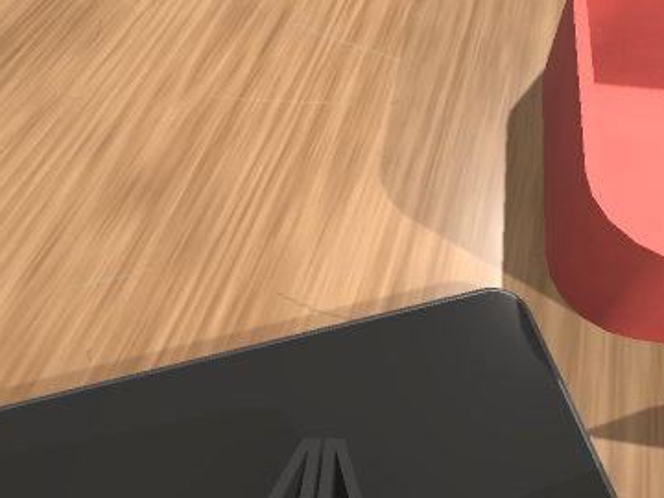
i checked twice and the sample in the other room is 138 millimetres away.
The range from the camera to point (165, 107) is 204 millimetres.
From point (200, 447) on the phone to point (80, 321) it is 55 millimetres.
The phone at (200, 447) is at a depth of 132 millimetres.
